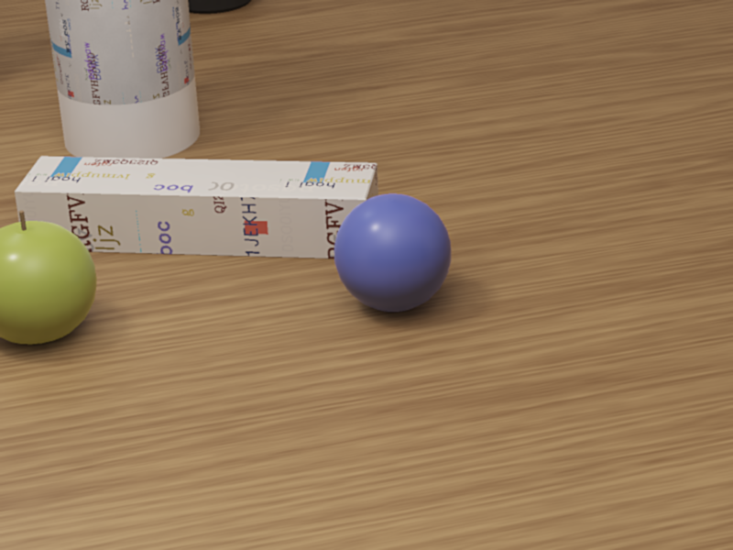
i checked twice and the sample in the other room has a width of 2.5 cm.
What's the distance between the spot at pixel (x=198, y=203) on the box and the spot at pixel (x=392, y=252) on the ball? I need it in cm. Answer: 14
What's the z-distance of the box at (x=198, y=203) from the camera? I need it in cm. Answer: 91.4
